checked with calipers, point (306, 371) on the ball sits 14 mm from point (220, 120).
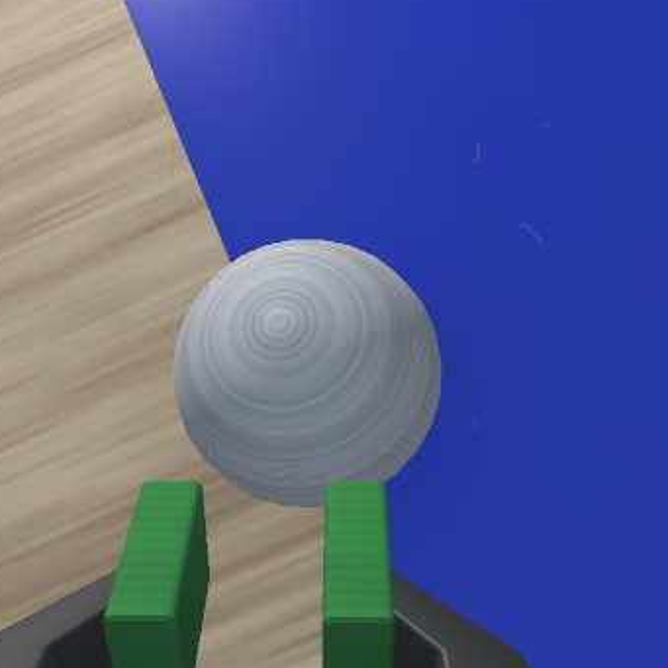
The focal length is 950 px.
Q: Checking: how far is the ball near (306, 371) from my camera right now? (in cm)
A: around 20.8 cm
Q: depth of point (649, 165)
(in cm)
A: around 28.7 cm
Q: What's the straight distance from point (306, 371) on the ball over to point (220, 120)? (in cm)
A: Roughly 13.9 cm. The 14 mm figure must have the wrong number or unit.
